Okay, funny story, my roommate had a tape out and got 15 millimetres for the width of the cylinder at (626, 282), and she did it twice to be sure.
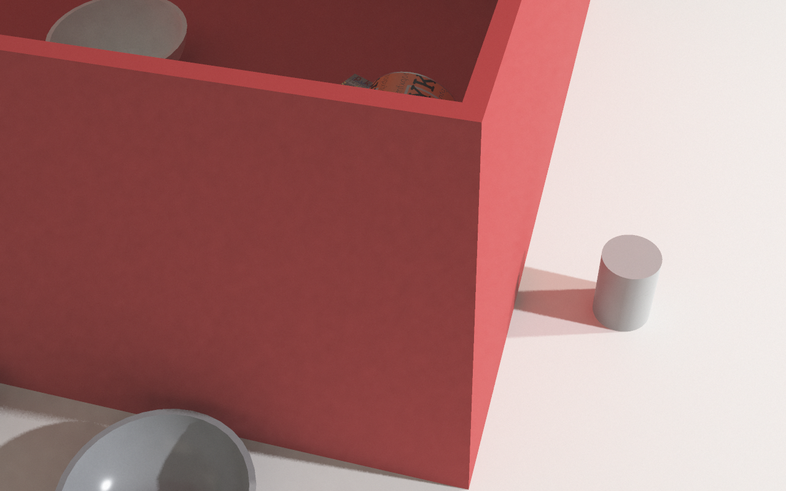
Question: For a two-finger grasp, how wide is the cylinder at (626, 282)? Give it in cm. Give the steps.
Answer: Real span = 1.5 cm (from the question)
Answer: 1.5 cm
